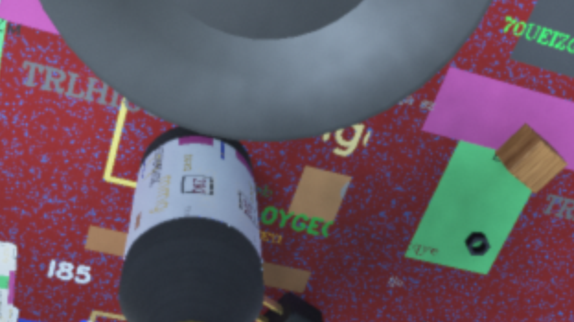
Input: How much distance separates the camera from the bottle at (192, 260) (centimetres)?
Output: about 30 centimeters
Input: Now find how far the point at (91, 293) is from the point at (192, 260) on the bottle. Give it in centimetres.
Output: about 16.9 centimeters
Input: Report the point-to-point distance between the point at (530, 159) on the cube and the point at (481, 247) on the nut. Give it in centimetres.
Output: about 7.6 centimeters
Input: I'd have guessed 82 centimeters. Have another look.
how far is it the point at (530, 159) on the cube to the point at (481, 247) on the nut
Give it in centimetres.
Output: about 7.6 centimeters
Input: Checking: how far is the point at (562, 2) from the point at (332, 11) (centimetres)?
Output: about 12 centimeters
